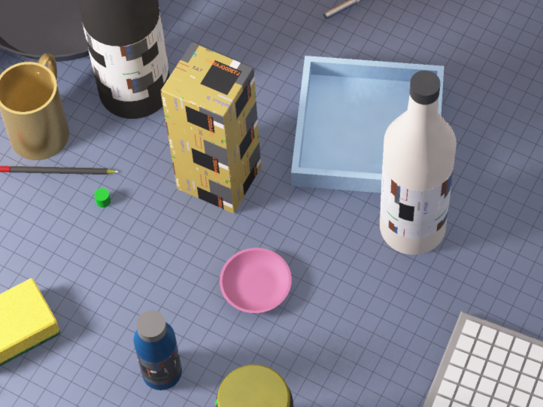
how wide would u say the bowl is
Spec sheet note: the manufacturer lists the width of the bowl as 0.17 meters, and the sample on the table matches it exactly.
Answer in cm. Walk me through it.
Actual size ≈ 17.0 cm (from the question)
There's nothing to calculate: the width is 17.0 cm.
